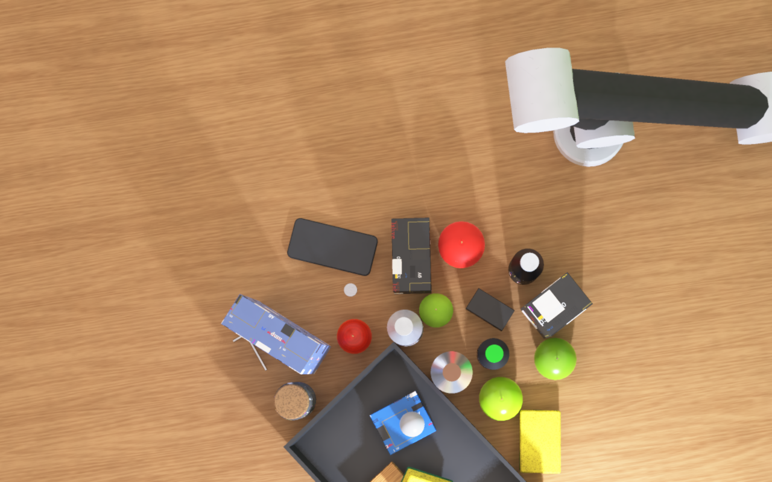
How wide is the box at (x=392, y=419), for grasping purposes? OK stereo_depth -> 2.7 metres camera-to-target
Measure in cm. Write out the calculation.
Distance from the camera ≈ 270.0 cm (given)
Edge pixels: (380, 434), (426, 410)
Span in the image = √((426 - 380)² + (434 - 410)²) = 52 px
Focal length ≈ 1230 px
Real span = distance from the camera × span in the image / focal length = 270.0 × 52 / 1230 = 11.4 cm
